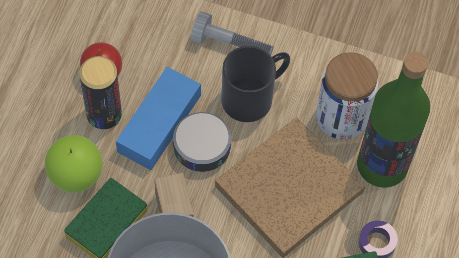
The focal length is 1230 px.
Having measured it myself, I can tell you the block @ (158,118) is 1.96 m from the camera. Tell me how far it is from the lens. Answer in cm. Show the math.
Distance from the camera = 196.0 cm (from the question)
No estimate is needed, so the answer is 196.0 cm.
